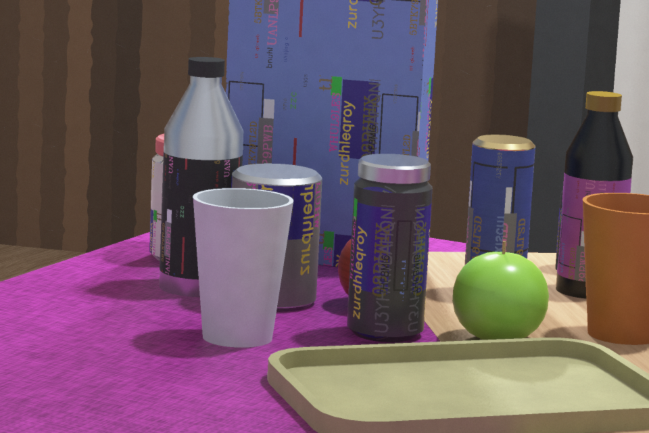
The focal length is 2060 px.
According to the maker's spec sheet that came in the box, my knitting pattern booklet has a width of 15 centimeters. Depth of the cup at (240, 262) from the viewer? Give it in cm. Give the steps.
Real span ≈ 12.7 cm
Edge pixels: (243, 189), (243, 347)
Span in the image = 347 - 189 = 158 px
Depth = focal length × real span / span in the image = 2060 × 12.7 / 158 = 165.6 cm
